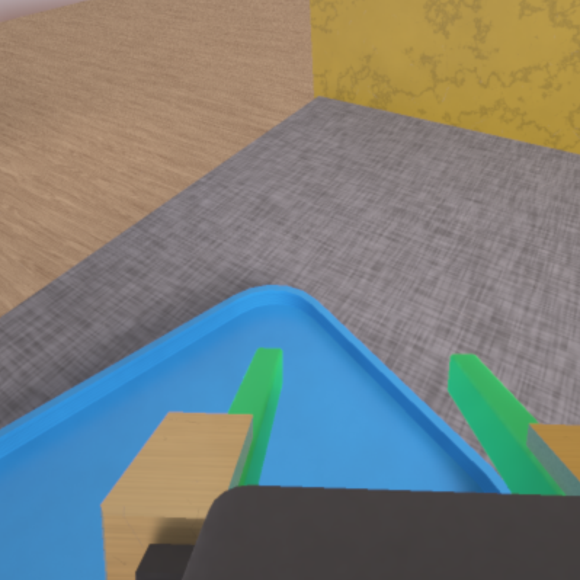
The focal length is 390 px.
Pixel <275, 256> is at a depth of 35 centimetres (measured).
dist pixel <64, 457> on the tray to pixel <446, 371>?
24.1 centimetres.
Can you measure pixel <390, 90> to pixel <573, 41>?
21.1 centimetres.
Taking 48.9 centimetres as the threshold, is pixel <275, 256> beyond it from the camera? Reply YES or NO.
NO.
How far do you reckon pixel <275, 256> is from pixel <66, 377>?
17.7 centimetres.
